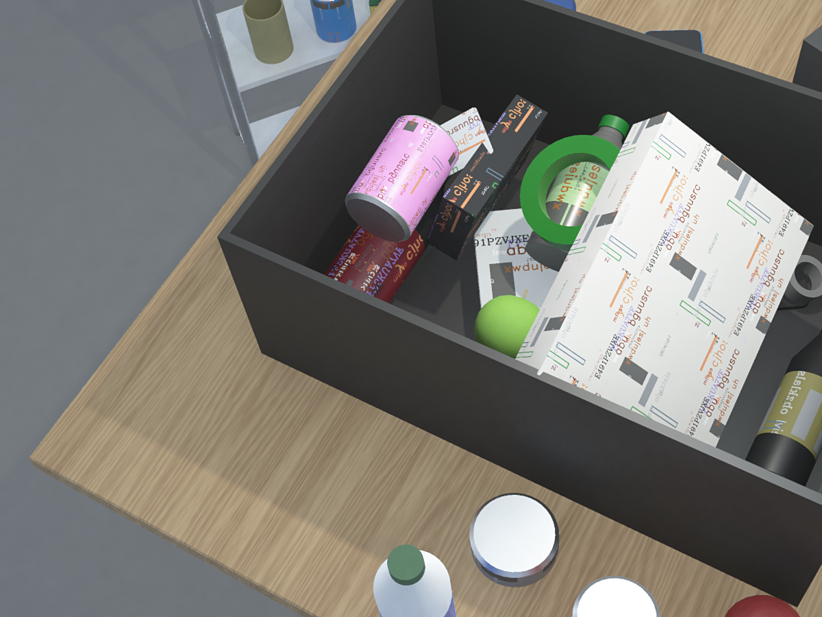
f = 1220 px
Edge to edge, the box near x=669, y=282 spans 199 millimeters.
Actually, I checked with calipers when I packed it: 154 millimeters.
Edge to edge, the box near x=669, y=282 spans 154 millimeters.
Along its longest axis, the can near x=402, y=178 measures 97 millimeters.
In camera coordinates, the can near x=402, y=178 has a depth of 915 millimeters.
